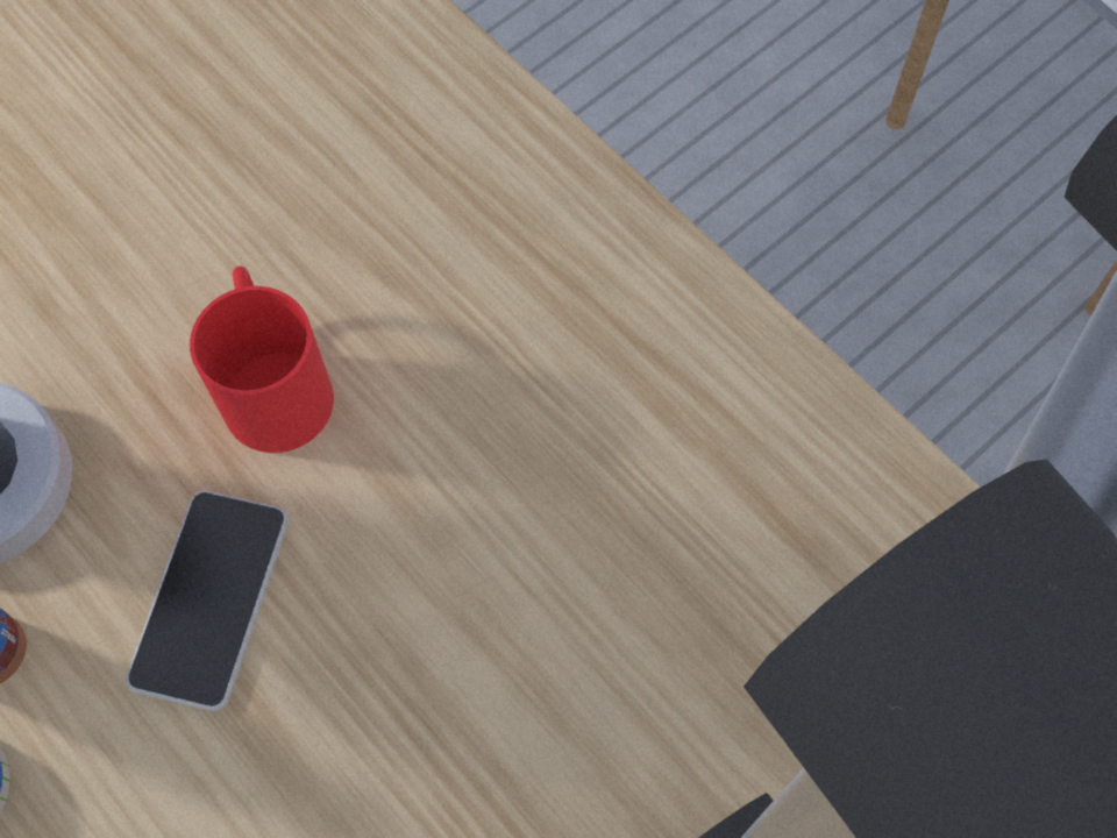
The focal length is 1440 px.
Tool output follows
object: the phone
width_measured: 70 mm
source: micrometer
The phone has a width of 70 mm.
